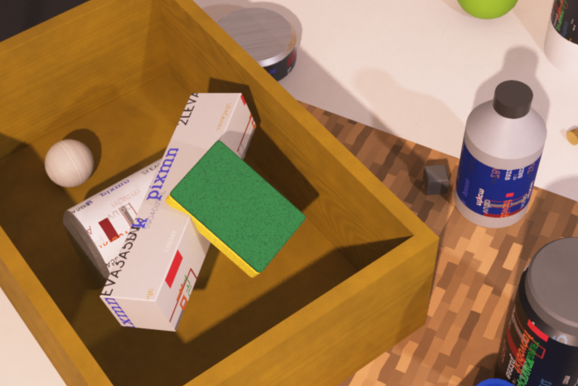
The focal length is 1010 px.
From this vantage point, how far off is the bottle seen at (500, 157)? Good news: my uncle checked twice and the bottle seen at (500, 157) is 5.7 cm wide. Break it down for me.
Actual size = 5.7 cm, as given
Opposite edges: (462, 144), (539, 163)
Size in pixels = sqrt((539 - 462)^2 + (163 - 144)^2) = 79 px
Distance from the camera = focal length * actual size / size in pixels = 1010 * 5.7 / 79 = 72.9 cm
